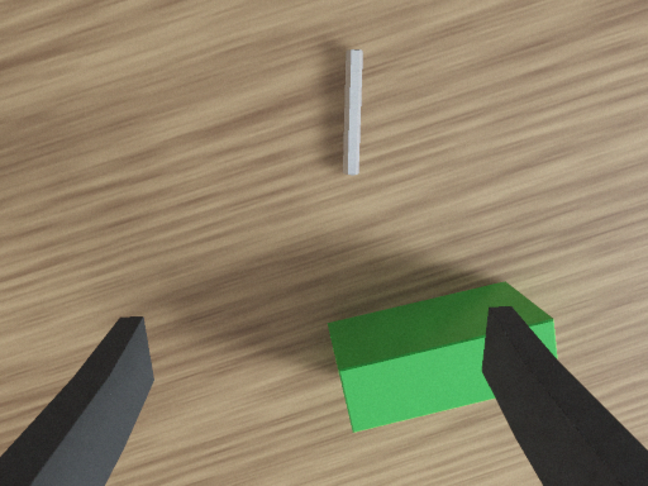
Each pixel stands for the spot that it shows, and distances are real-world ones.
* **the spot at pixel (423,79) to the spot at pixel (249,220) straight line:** 9.1 cm.
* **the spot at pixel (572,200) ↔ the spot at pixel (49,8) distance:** 22.3 cm.
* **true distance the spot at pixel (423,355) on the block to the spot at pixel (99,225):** 13.8 cm.
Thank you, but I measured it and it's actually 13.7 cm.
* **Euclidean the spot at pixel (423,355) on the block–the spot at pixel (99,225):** 13.7 cm.
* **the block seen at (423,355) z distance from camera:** 19.1 cm.
